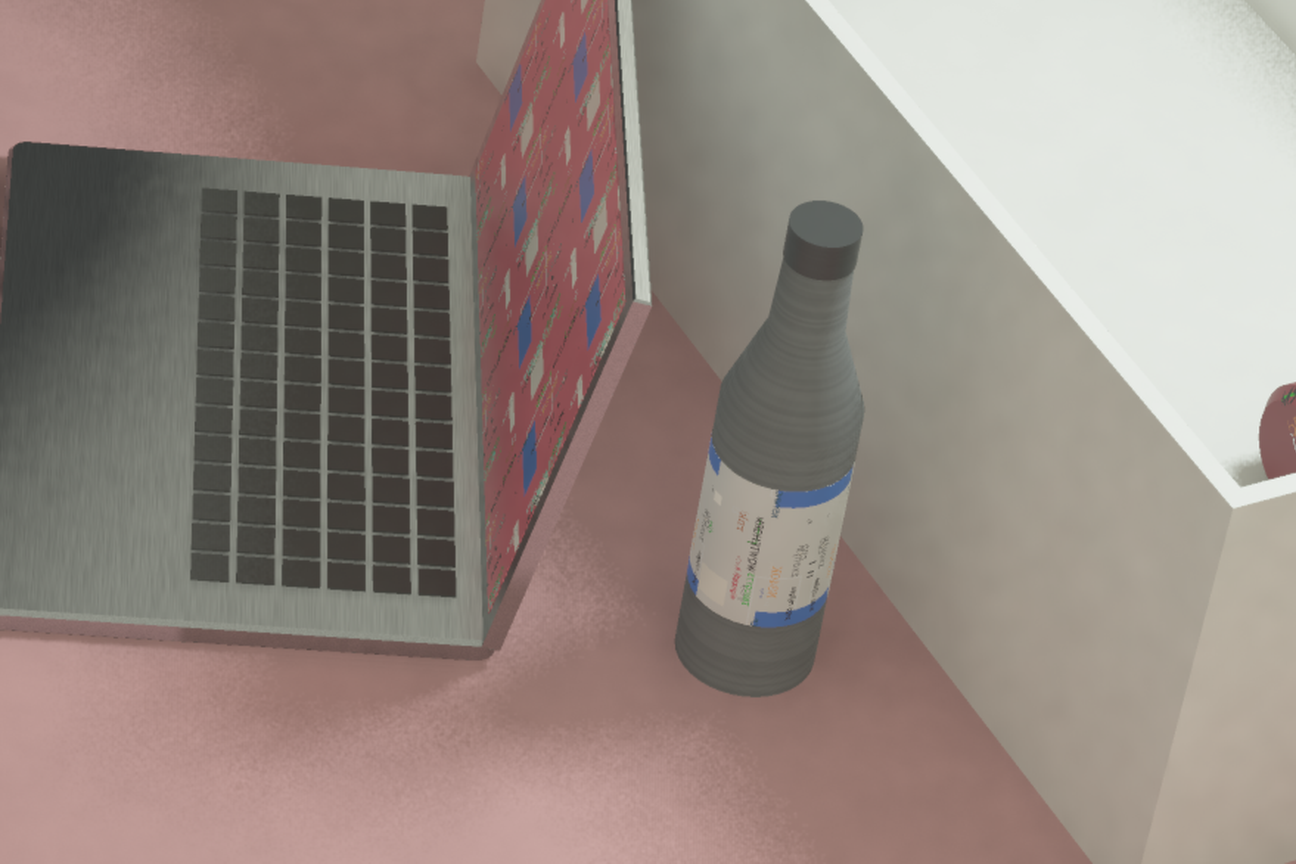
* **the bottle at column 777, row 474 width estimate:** 6 centimetres.
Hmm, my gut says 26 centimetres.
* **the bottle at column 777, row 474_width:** 6 centimetres.
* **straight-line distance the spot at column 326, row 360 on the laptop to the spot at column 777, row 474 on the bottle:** 28 centimetres.
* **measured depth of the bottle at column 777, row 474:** 233 centimetres.
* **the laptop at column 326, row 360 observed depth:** 252 centimetres.
